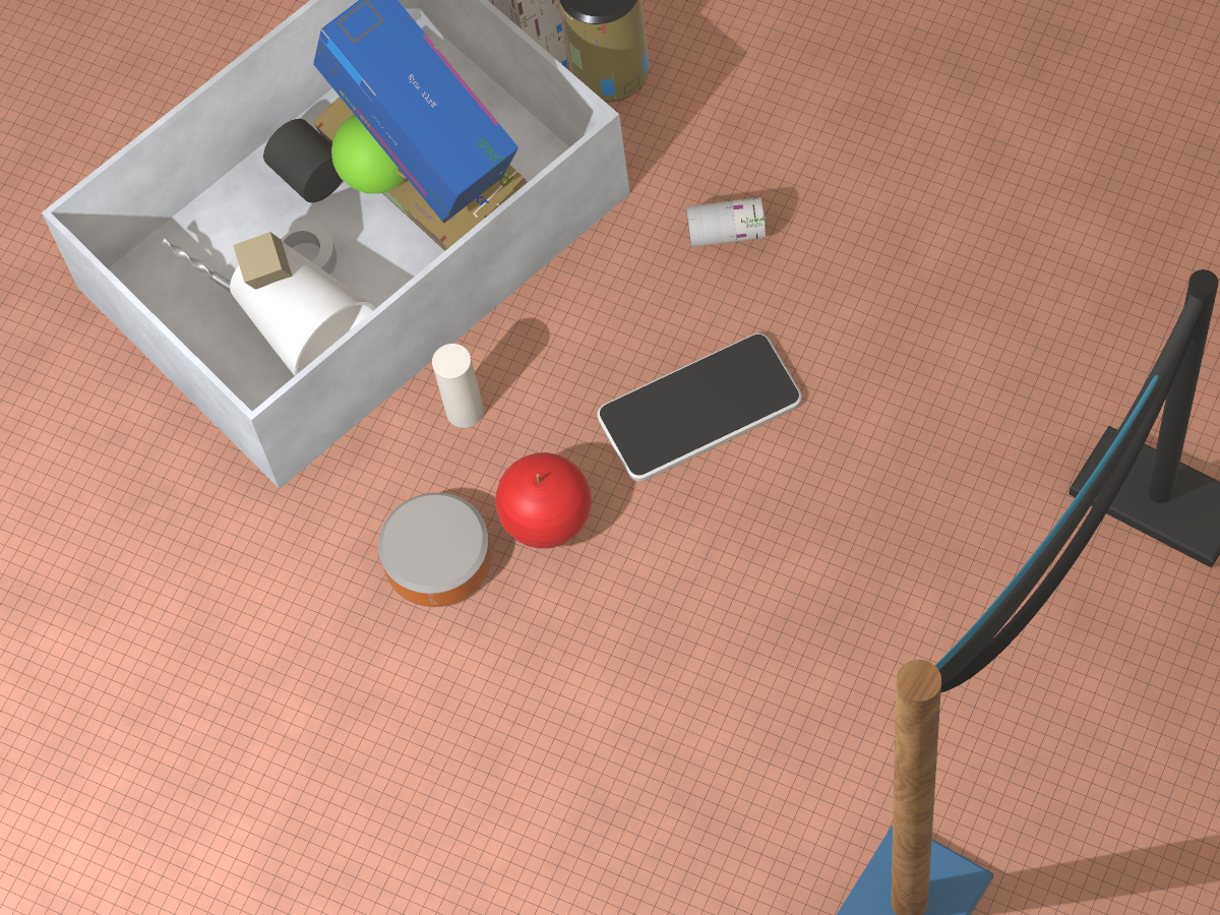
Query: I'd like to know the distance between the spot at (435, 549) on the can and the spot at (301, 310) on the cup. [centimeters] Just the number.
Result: 22
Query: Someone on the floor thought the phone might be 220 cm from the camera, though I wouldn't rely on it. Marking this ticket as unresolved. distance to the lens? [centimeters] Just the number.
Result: 232
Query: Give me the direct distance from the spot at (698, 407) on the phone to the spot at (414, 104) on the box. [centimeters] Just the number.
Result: 33
